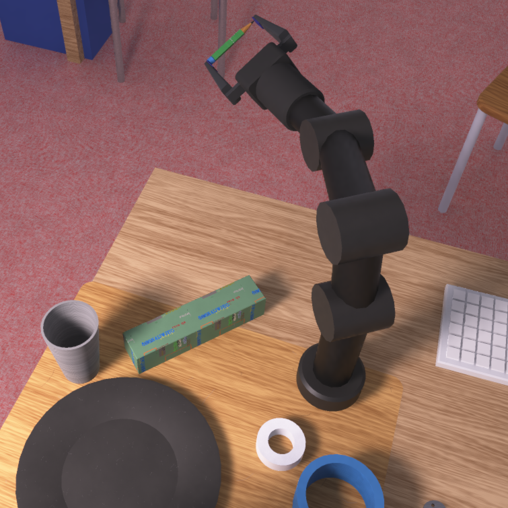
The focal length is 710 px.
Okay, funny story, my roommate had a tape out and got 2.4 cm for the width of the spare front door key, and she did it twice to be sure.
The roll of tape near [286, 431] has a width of 5.7 cm.
